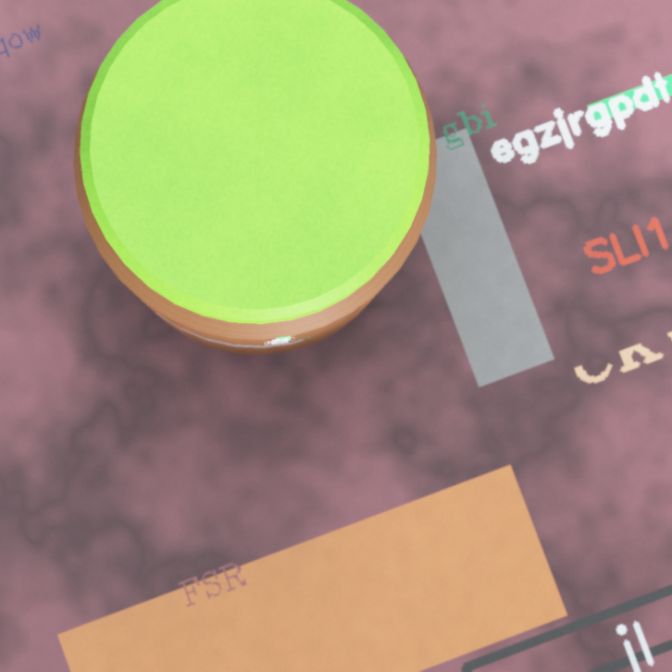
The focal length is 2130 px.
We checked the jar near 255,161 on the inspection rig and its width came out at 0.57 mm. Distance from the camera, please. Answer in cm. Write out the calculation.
0.57 mm can't be right, so I'll go by the picture.
Physical span ≈ 7.0 cm
Edge pixels: (121, 37), (388, 279)
Apparent span = √((388 − 121)² + (279 − 37)²) = 360 px
Depth = focal length × physical span ÷ apparent span = 2130 × 7.0 ÷ 360 = 41.4 cm
